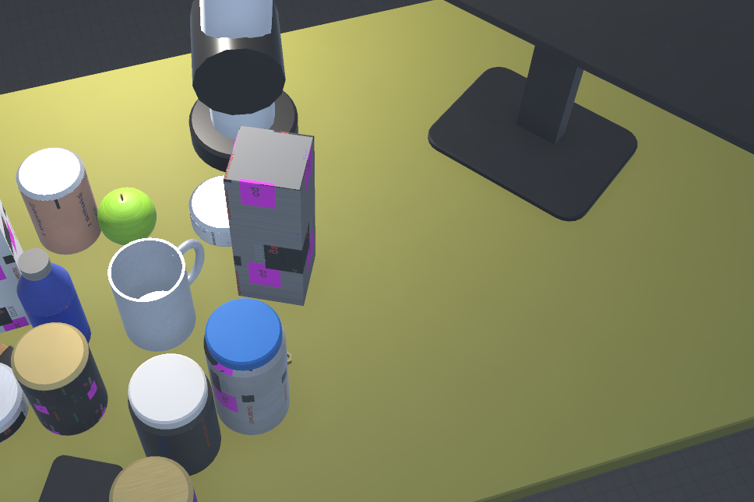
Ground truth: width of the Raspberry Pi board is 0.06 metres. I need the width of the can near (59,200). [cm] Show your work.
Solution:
Distance from the camera ≈ 107.0 cm
Opposite edges: (29, 213), (90, 188)
Size in pixels = √((90 - 29)² + (213 - 188)²) = 66 px
Focal length ≈ 980 px
Actual size = distance from the camera · size in pixels / focal length = 107.0 · 66 / 980 = 7.2 cm
